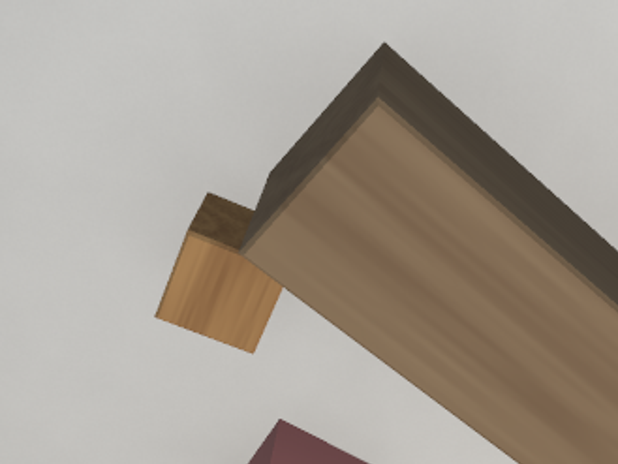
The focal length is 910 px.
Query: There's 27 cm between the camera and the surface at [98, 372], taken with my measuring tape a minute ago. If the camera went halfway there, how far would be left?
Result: 13.5 cm
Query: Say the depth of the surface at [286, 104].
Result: 23.2 cm
